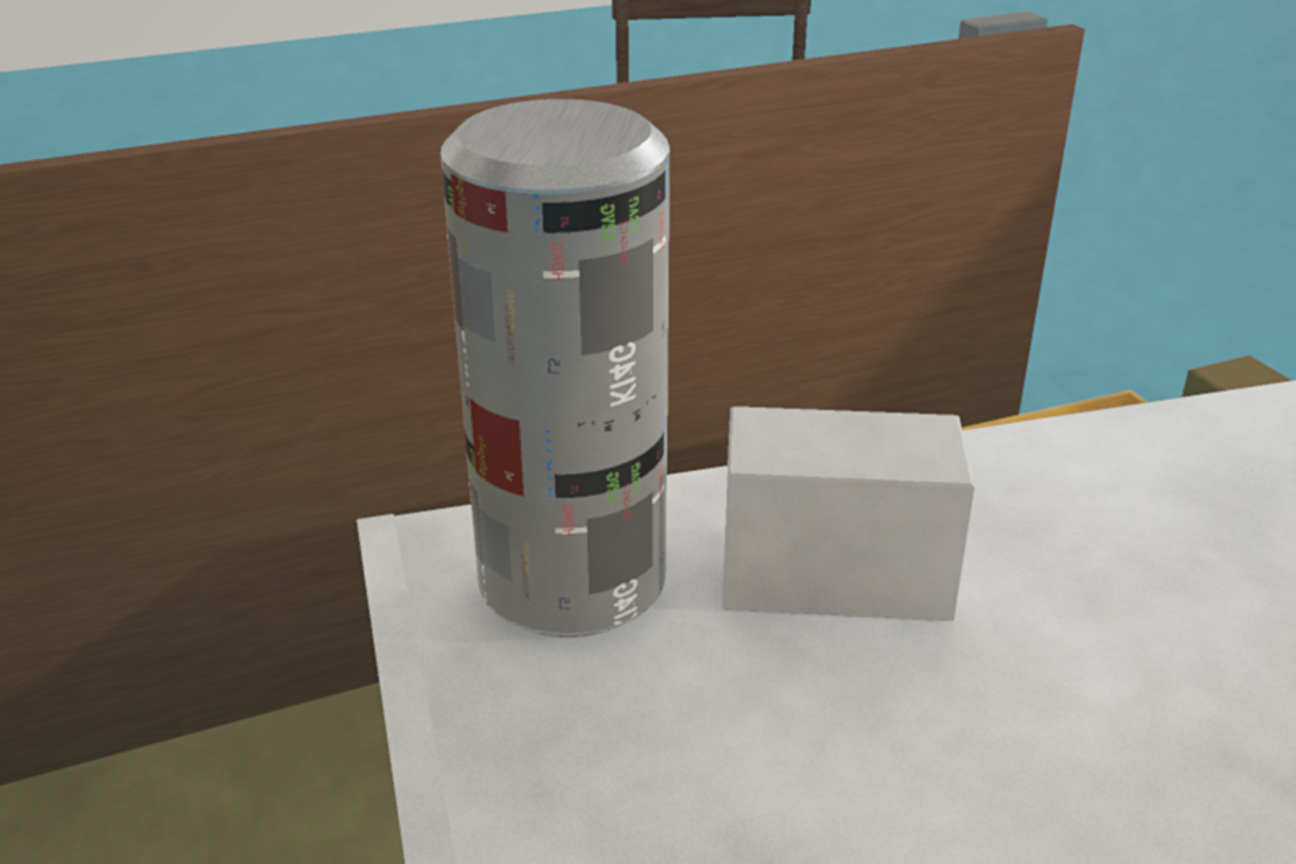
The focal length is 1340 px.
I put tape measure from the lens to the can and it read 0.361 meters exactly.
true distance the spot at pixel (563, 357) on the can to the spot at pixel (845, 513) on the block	0.104 meters
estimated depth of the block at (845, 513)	0.406 meters
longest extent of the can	0.16 meters
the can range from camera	0.361 meters
